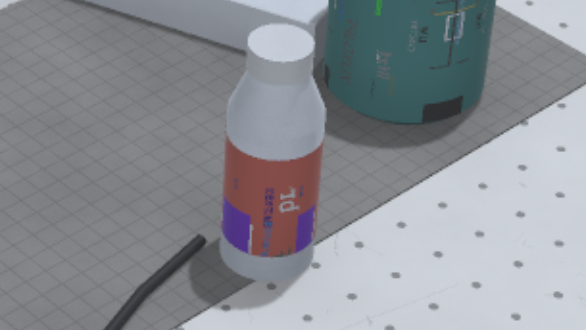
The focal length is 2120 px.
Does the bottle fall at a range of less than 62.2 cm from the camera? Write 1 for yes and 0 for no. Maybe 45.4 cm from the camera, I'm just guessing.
0
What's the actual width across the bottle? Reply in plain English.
Around 4.4 cm across.
